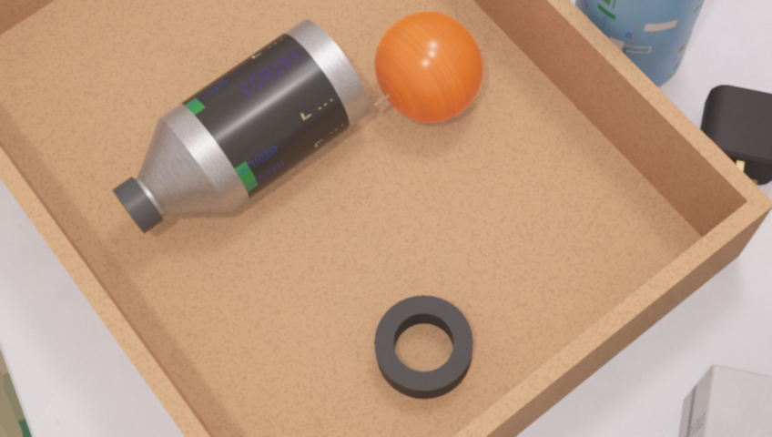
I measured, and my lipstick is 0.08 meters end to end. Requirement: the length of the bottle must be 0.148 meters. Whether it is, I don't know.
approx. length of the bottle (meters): 0.145
